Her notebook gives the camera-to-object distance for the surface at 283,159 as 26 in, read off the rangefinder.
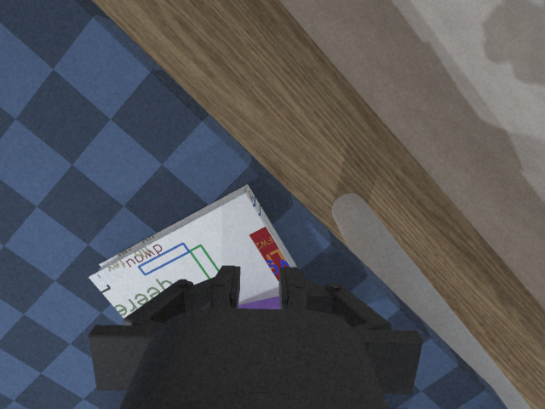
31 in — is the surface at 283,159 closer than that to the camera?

Yes.

